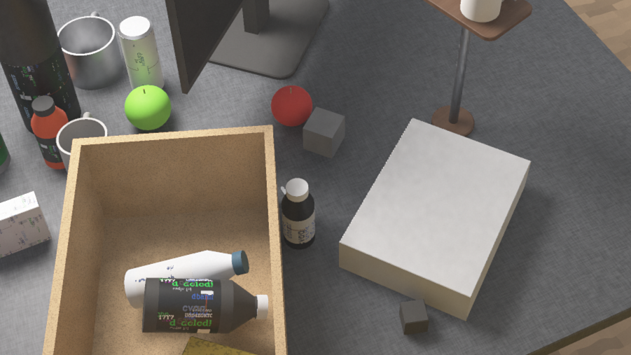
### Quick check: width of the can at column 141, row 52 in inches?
2 inches.

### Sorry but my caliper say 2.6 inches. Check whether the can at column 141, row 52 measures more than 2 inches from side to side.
Yes.

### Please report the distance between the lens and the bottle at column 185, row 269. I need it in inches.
55.7 inches.

